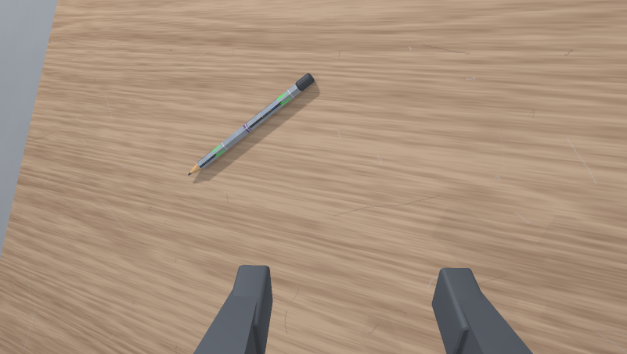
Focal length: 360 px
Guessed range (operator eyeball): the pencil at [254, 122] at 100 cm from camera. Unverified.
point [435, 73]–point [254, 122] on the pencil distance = 11.7 cm
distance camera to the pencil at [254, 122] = 24.3 cm
